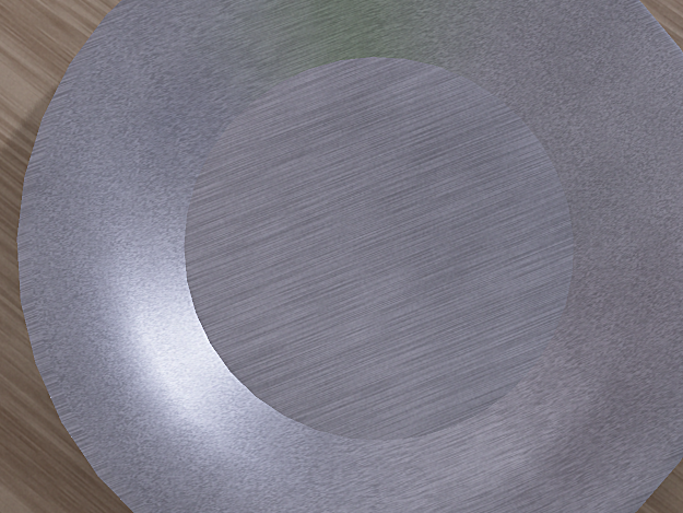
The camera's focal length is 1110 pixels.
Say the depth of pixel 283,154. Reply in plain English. Its depth is about 12 inches.
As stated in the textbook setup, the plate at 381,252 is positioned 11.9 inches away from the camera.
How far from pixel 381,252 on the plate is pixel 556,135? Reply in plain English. Straight line: 2.3 inches.
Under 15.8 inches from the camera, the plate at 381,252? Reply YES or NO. YES.
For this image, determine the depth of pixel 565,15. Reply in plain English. It's 11.9 inches away.
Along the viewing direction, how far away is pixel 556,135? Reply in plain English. 12 inches.
